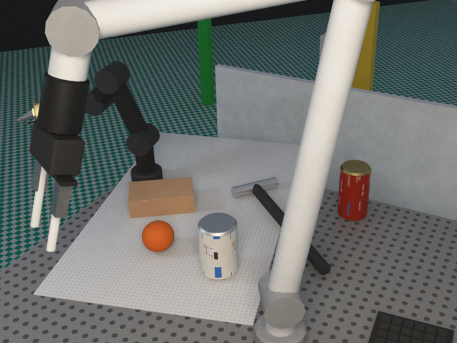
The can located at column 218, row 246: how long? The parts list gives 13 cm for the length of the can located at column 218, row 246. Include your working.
True size = 13.0 cm, as given
No estimate is needed, so the answer is 13.0 cm.
